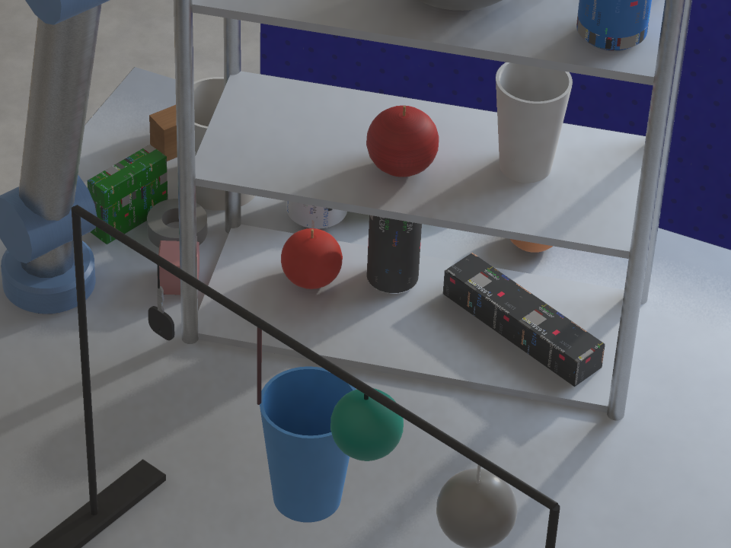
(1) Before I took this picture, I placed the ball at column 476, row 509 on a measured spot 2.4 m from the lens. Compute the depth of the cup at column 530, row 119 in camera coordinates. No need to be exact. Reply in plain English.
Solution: It's 3 m away.
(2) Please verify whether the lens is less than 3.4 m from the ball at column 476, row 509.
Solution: Yes.
